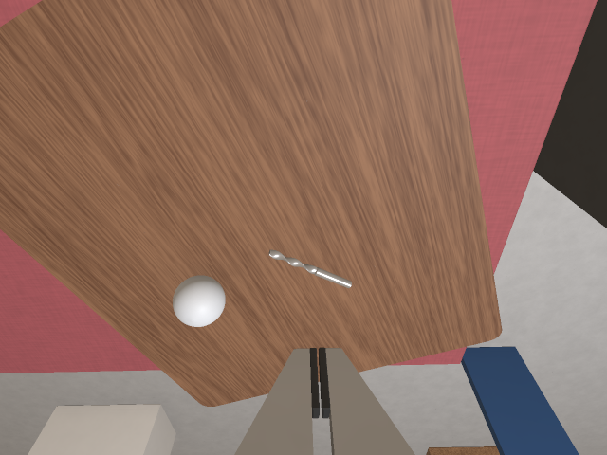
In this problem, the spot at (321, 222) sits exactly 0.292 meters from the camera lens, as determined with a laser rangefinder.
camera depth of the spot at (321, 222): 0.292 meters
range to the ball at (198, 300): 0.292 meters
